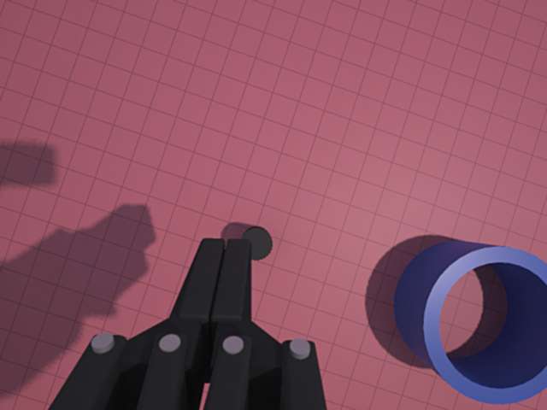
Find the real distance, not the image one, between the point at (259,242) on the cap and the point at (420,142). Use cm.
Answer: 14.1 cm
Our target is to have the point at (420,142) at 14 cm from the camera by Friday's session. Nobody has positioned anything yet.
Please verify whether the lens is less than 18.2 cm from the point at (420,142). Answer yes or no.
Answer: no
